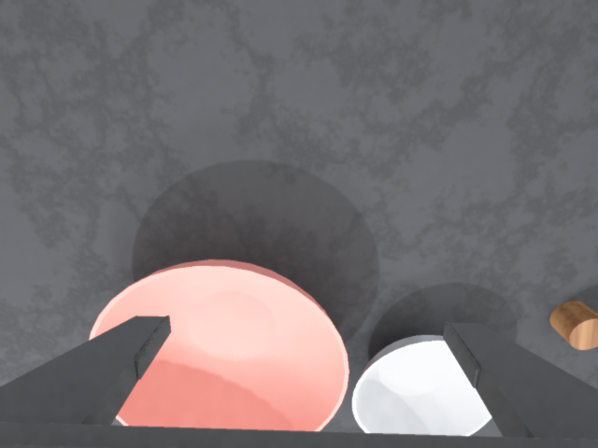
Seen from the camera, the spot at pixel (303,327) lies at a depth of 300 mm.
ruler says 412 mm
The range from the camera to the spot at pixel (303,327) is 412 mm.
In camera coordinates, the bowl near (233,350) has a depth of 442 mm.
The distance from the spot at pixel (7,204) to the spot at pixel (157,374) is 247 mm.
